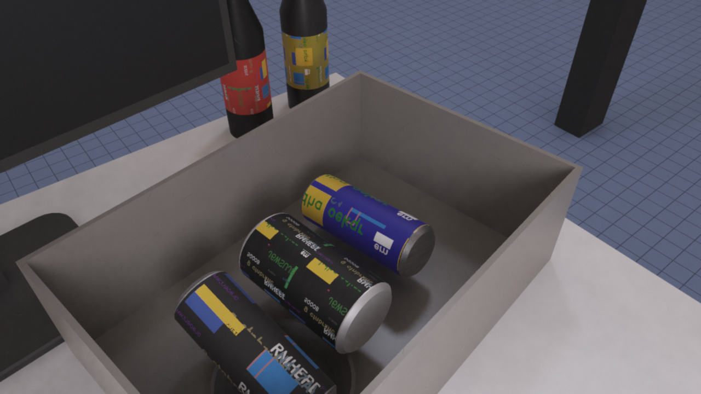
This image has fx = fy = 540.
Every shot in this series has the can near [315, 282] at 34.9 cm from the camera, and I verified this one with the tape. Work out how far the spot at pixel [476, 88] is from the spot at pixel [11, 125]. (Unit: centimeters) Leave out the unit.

143.3

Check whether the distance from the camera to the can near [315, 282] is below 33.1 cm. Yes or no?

No.

